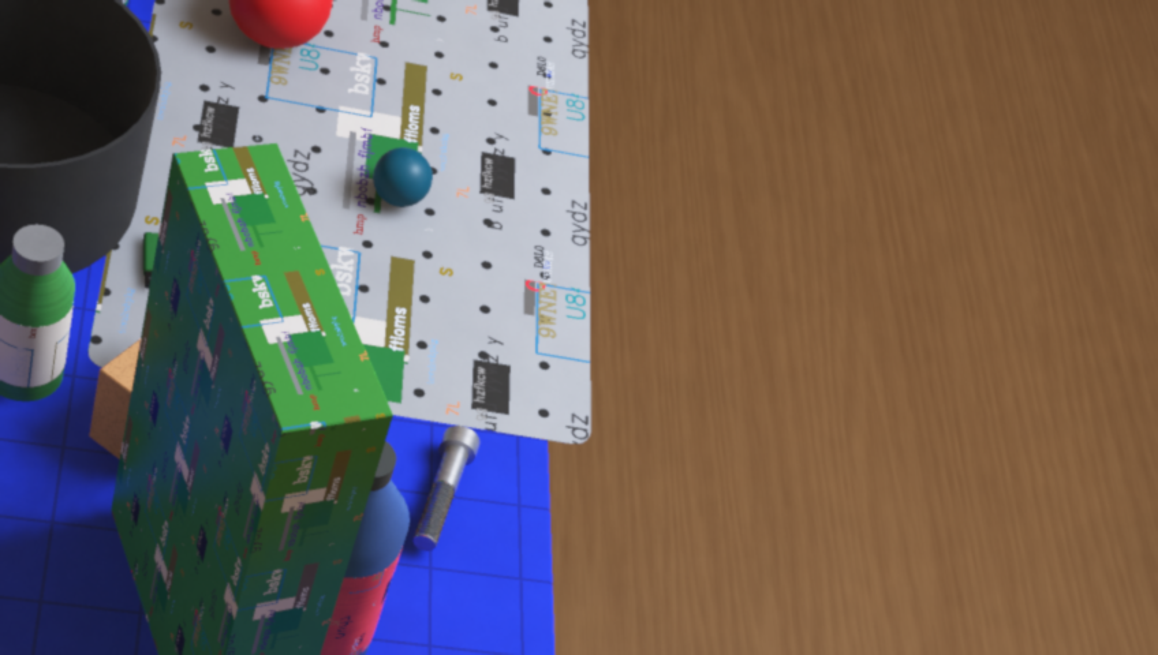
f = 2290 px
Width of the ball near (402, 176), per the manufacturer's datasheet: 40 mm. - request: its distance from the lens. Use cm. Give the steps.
Actual size = 4.0 cm (given)
Opposite edges: (381, 156), (423, 197)
Apparent size = √((423 - 381)² + (197 - 156)²) = 59 px
Distance = focal length · actual size / apparent size = 2290 · 4.0 / 59 = 155.3 cm
